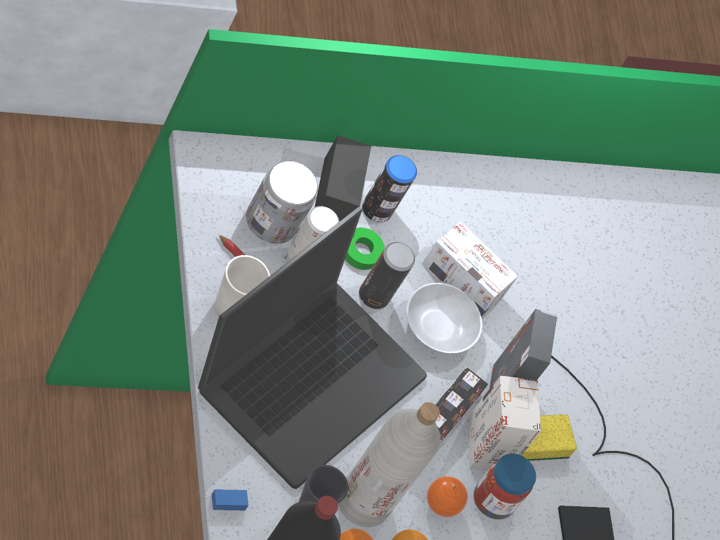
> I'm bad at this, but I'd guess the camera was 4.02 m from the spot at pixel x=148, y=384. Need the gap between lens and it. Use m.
5.38 m
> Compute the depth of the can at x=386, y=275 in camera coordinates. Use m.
4.46 m
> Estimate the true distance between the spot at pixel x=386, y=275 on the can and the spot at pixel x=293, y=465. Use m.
0.35 m
